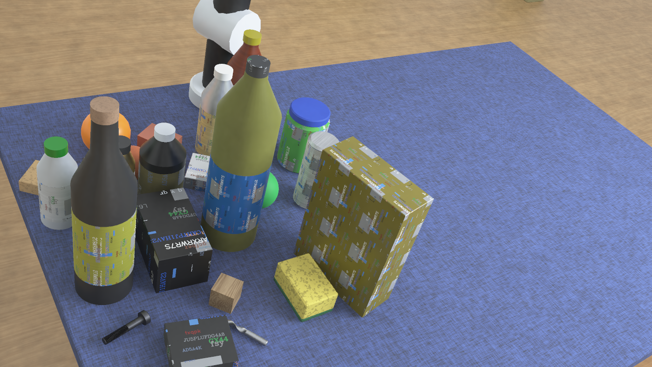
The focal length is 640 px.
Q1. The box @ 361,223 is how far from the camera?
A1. 862 millimeters

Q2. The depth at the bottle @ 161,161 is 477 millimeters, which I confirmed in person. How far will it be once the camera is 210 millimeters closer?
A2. 267 millimeters

